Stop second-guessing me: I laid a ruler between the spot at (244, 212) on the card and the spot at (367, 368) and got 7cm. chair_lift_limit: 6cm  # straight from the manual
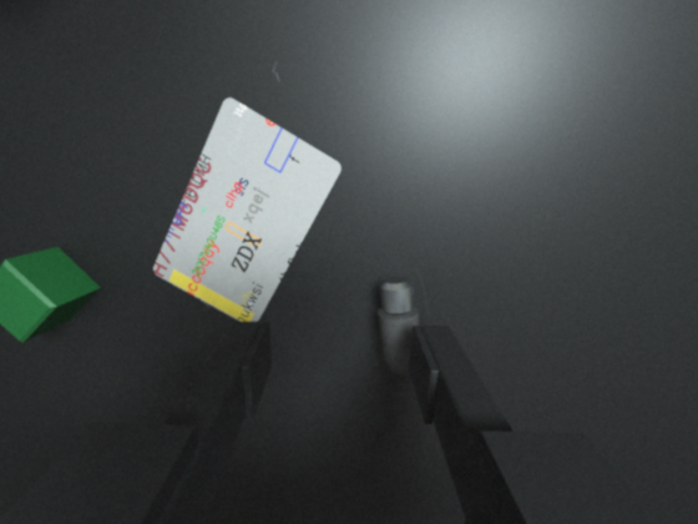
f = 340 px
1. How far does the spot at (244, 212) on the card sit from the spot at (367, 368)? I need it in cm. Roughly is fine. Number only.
7
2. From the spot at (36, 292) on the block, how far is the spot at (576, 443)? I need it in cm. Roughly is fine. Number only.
14
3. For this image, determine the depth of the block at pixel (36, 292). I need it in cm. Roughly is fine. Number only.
10
